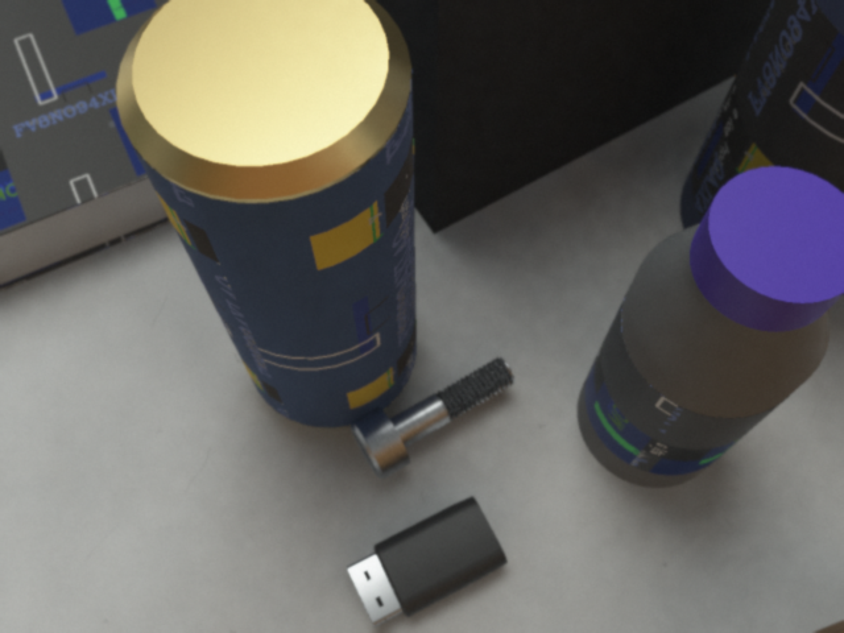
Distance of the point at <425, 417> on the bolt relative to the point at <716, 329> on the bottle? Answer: 9.8 cm.
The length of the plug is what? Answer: 4 cm.
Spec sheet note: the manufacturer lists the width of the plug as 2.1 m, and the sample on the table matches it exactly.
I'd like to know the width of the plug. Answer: It looks closer to 2.1 cm, so I'd double-check that 2.1 m.
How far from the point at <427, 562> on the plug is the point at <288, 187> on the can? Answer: 12.9 cm.
